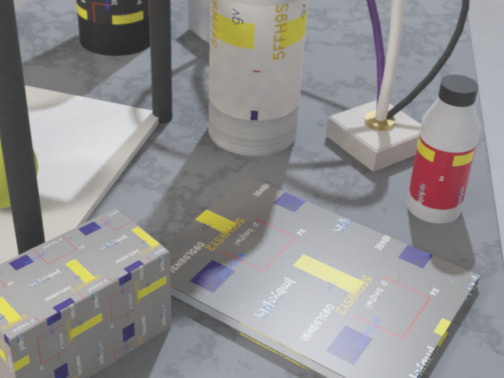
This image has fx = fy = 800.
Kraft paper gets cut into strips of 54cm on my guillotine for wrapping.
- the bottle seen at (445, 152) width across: 4.7cm
